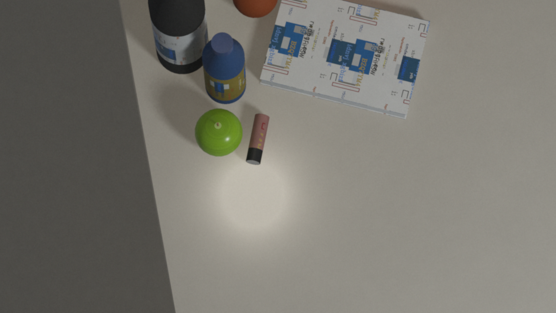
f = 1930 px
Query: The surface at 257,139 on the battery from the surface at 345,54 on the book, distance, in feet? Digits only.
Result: 0.6
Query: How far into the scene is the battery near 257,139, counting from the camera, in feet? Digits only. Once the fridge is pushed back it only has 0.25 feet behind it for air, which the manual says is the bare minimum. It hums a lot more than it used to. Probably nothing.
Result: 8.9
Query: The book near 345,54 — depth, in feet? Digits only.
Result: 9
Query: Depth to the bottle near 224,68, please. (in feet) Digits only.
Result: 8.6
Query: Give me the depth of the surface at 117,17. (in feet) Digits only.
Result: 12
